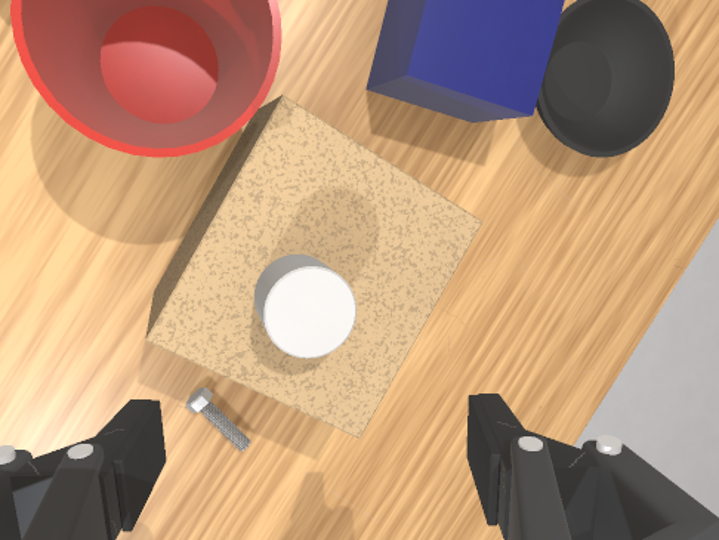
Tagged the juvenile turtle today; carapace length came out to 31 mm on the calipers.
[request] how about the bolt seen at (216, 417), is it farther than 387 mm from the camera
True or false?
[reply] False.
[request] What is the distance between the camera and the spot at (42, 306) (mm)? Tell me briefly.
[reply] That's 309 mm.
